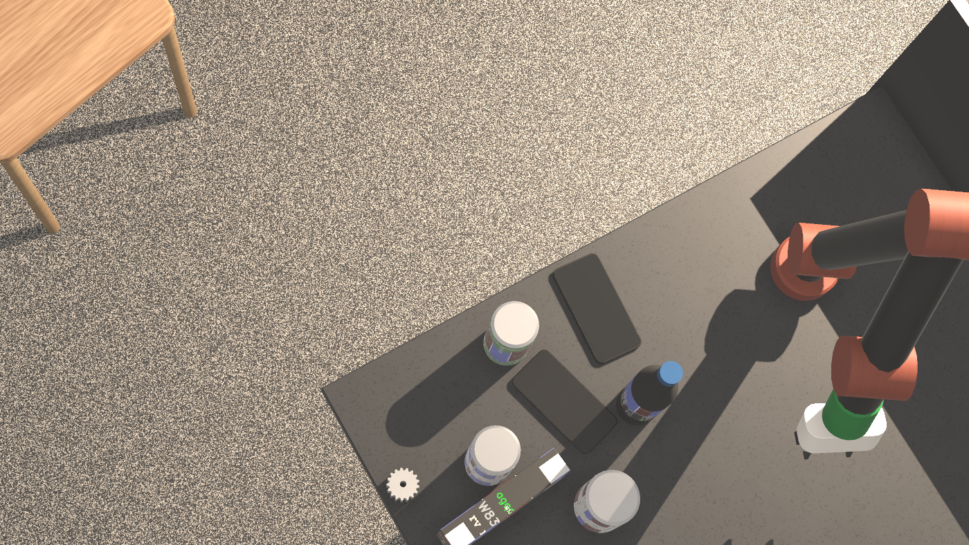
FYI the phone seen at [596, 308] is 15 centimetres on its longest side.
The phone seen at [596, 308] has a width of 7 centimetres.
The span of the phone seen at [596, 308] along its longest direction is 15 centimetres.
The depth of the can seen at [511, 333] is 187 centimetres.
